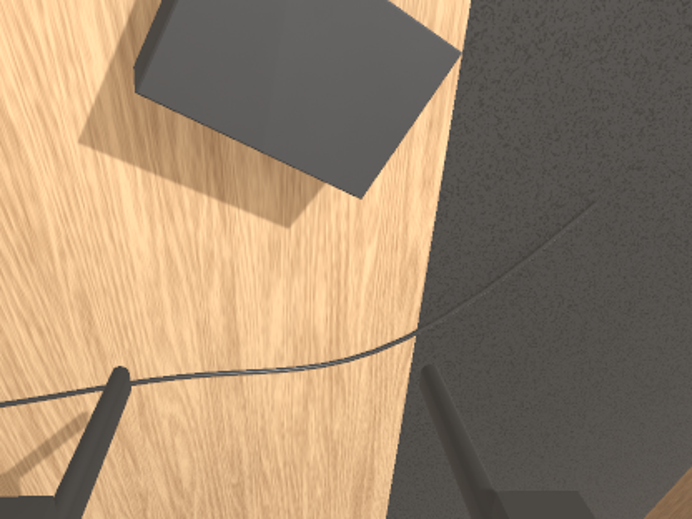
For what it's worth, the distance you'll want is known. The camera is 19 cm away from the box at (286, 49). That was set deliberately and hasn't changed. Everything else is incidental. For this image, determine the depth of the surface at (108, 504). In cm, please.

About 34.4 centimetres.

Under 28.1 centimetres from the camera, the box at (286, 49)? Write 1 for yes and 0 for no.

1

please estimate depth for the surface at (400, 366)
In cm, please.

About 35.3 centimetres.

